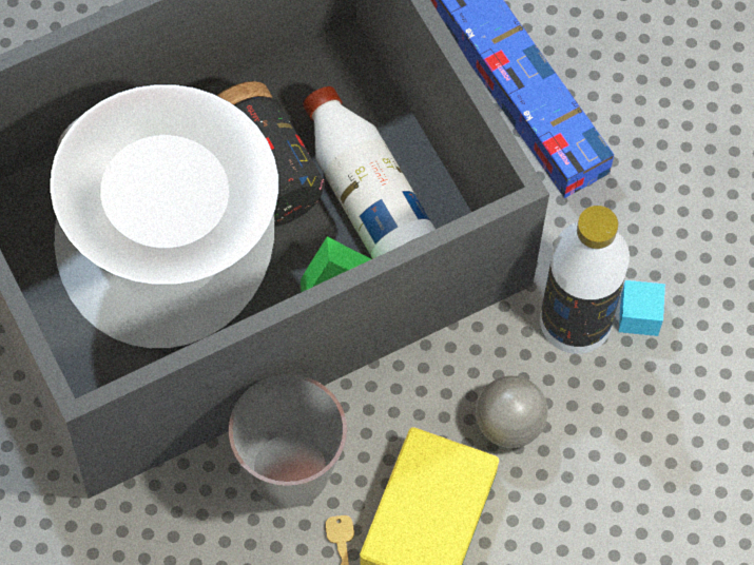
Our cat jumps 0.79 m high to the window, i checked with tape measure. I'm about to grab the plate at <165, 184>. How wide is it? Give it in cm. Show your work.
Distance ≈ 185.7 cm
Endpoints: (52, 184), (277, 184)
Apparent size = 277 - 52 = 225 px
Focal length ≈ 2400 px
Real size = distance · apparent size / focal length = 185.7 · 225 / 2400 = 17.4 cm
